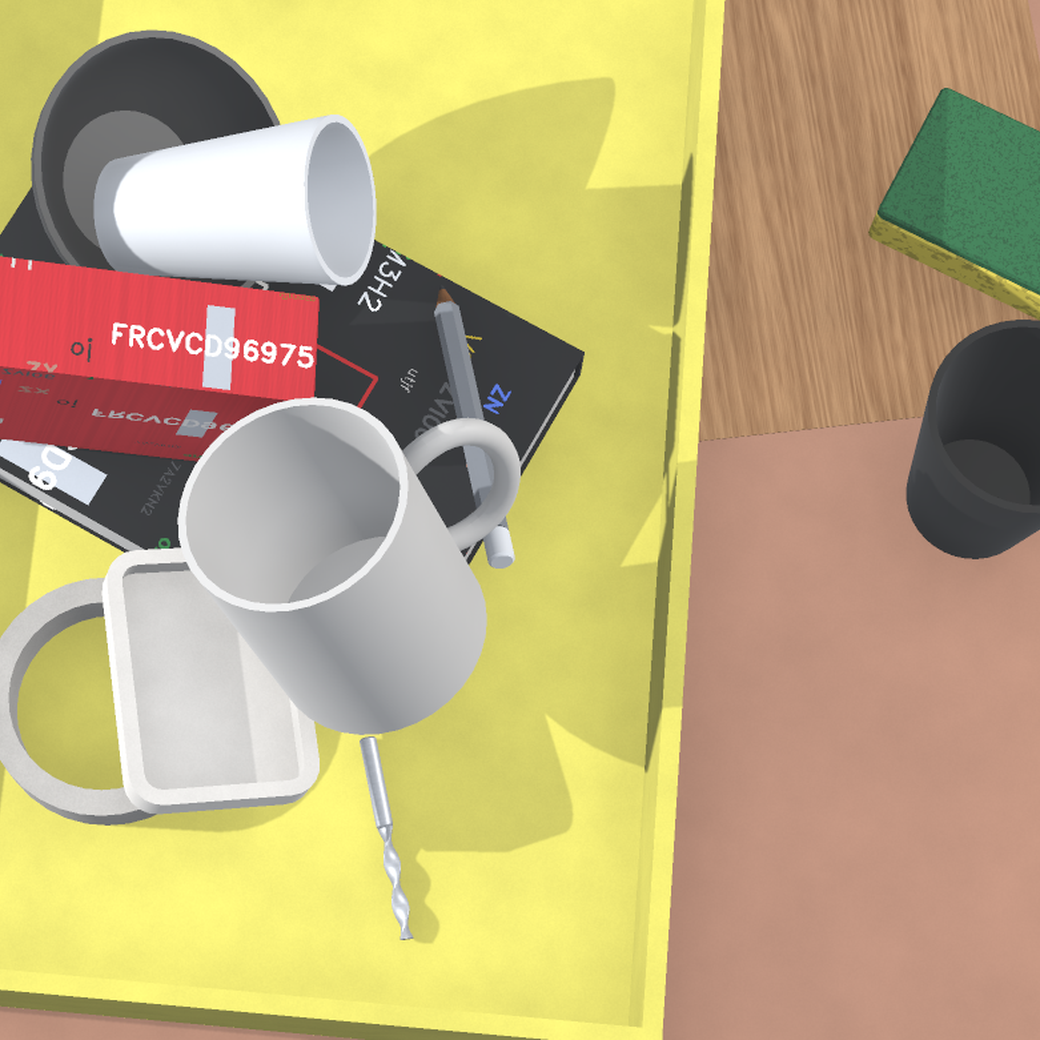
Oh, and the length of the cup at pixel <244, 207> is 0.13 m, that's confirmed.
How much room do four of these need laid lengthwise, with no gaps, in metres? 0.52
